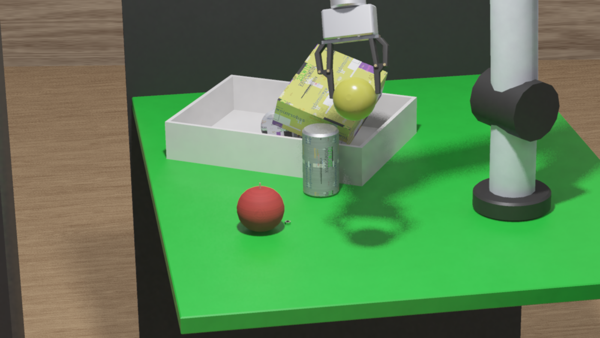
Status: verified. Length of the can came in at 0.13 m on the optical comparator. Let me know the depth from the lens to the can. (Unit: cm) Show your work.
Real size ≈ 13.0 cm (your figure)
Opposite edges: (320, 123), (321, 197)
Apparent size = √((321 - 320)² + (197 - 123)²) = 74 px
Focal length ≈ 1830 px
Distance = focal length × real size / apparent size = 1830 × 13.0 / 74 = 321.5 cm
